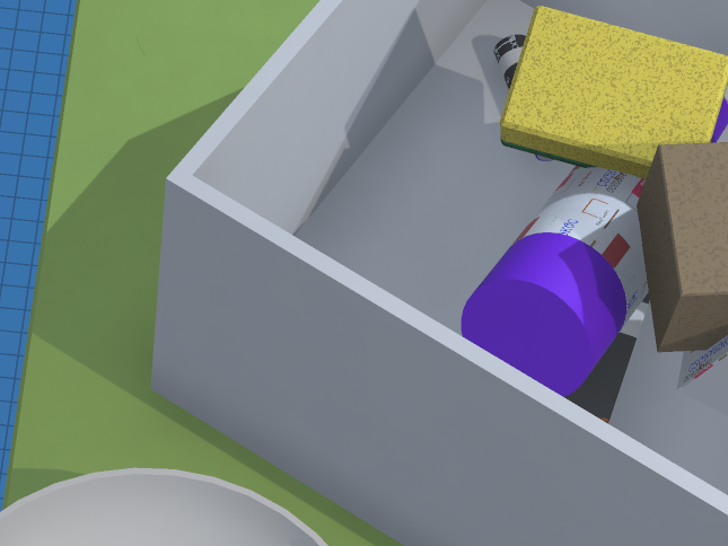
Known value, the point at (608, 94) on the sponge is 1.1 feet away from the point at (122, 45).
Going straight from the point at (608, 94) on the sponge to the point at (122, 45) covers 1.1 feet.
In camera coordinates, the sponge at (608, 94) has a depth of 5.1 feet.
